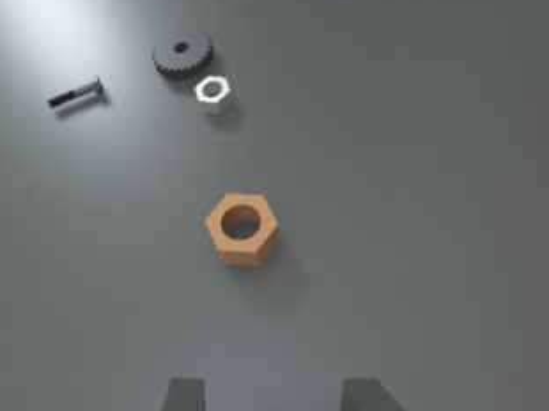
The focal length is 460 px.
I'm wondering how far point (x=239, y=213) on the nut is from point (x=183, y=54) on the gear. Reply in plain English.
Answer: About 12.5 centimeters.
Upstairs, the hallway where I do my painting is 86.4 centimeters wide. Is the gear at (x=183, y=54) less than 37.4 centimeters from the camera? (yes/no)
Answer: yes
